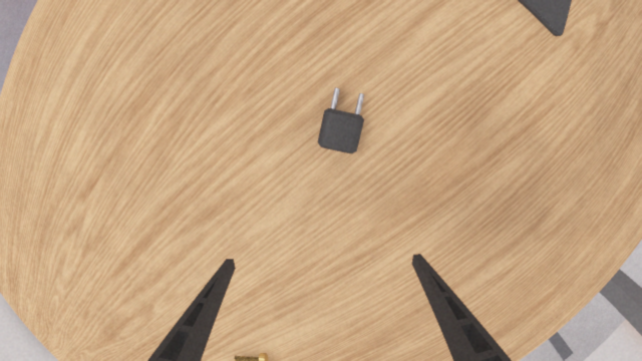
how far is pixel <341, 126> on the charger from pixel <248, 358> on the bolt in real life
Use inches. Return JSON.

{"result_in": 12}

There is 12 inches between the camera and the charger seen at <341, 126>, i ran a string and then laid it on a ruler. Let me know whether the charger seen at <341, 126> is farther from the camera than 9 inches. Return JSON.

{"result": true}

